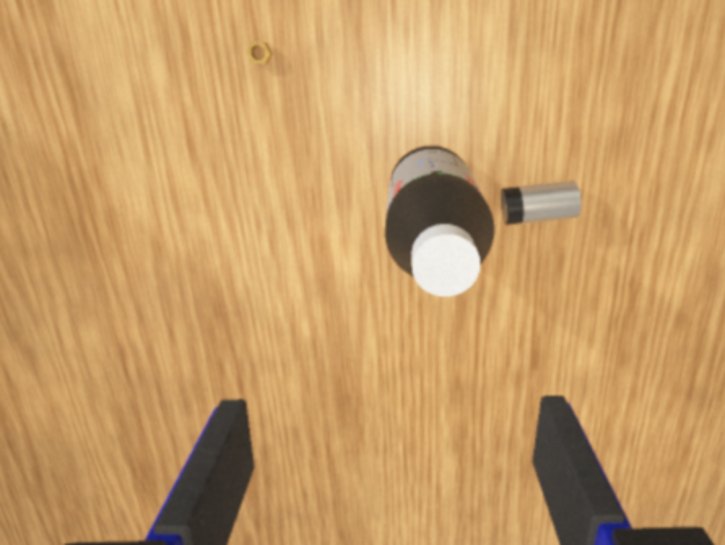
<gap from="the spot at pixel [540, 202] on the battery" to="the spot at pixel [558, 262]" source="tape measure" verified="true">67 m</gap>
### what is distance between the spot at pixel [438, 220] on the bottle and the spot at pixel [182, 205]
210mm.

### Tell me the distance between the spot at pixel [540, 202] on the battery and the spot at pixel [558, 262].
That 67 m doesn't fit this picture. I'd estimate 67mm.

